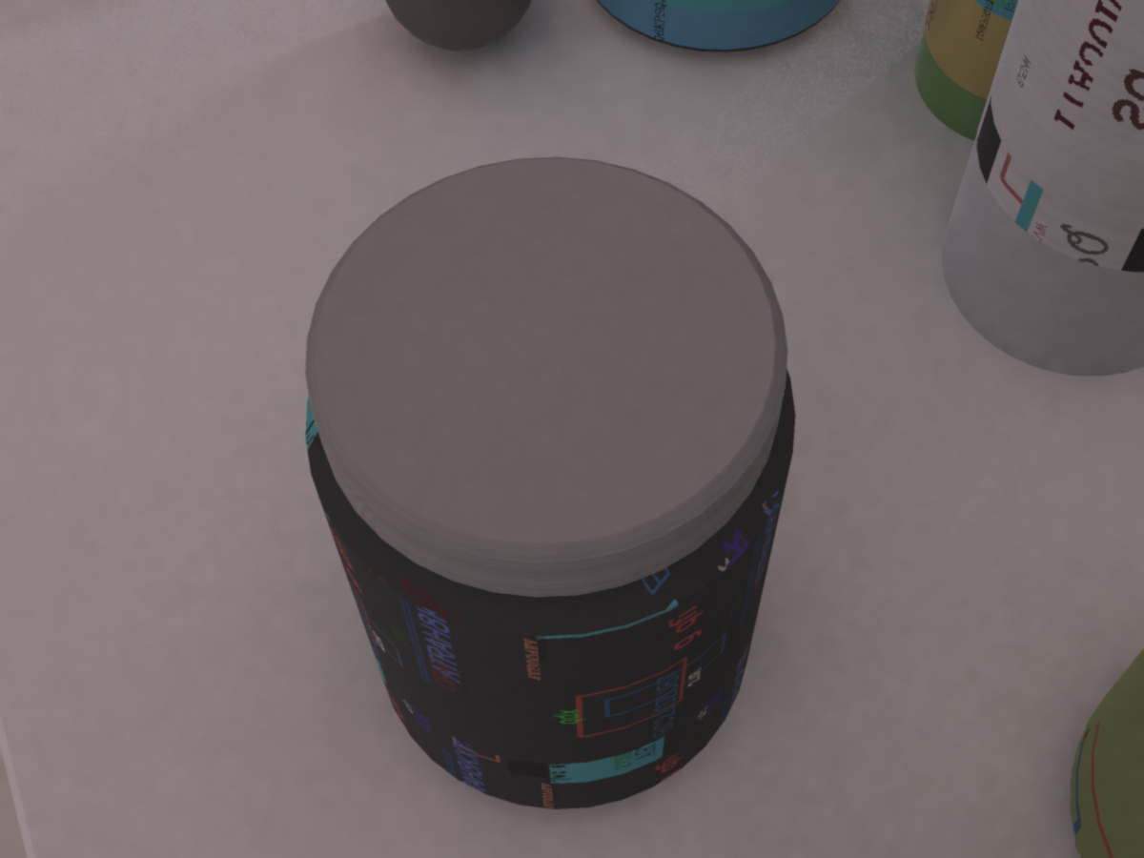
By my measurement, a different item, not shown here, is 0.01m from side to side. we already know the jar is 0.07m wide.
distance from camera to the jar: 0.207m
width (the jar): 0.07m
